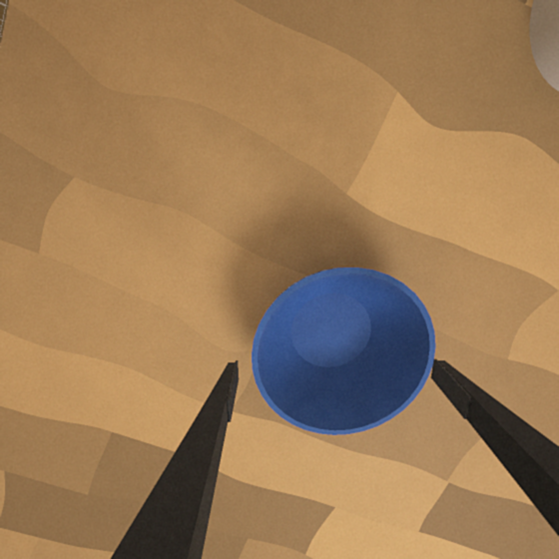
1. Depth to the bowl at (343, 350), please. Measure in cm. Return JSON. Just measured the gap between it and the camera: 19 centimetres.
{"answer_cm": 19}
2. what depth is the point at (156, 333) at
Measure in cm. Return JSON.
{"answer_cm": 18.5}
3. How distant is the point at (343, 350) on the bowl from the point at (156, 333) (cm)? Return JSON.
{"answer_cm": 11.5}
